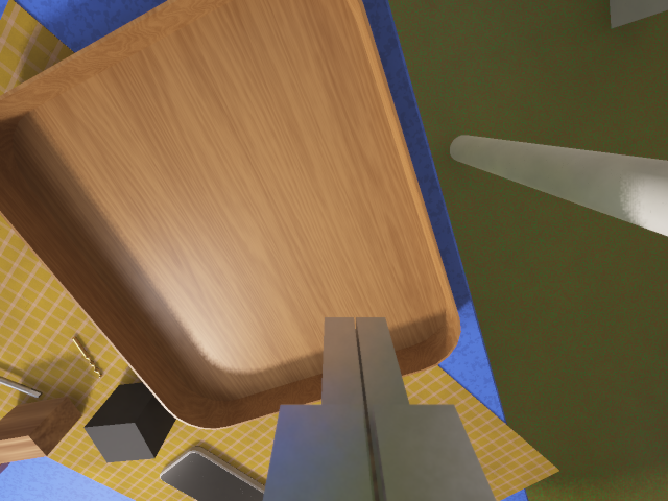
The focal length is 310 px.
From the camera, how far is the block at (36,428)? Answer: ~29.9 centimeters
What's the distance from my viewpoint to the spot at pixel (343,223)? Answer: ~25 centimeters
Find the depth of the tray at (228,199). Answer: ~24.3 centimeters
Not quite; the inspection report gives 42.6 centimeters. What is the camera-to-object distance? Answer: 42.6 centimeters
